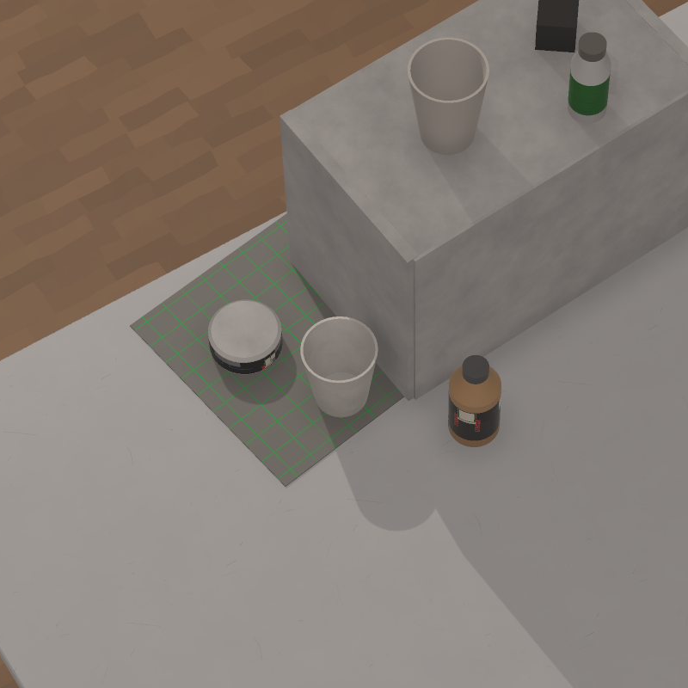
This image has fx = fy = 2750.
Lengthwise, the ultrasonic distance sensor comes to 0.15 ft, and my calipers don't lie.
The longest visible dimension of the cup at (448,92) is 0.4 ft.
